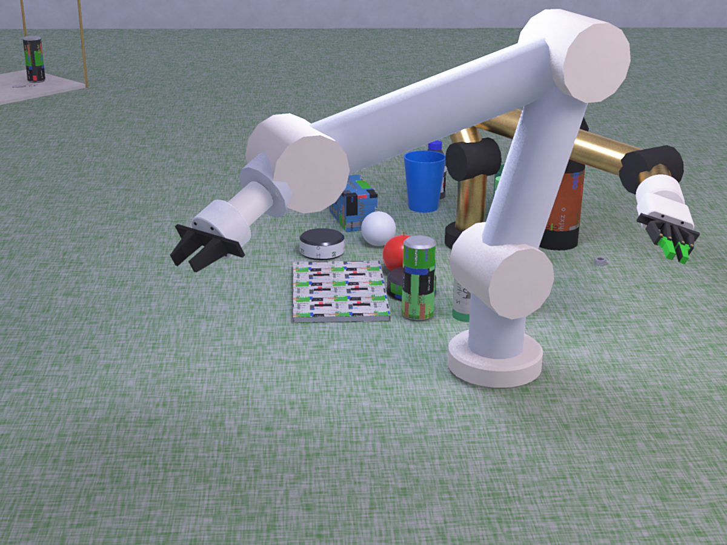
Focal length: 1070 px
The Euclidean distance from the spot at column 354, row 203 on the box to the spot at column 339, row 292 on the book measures 0.3m.
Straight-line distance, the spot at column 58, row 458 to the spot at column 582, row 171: 1.1m.
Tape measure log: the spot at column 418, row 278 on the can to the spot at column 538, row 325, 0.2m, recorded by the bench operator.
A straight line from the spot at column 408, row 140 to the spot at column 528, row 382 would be 0.4m long.
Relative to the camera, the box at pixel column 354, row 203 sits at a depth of 2m.
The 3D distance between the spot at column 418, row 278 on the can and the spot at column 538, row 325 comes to 0.2m.
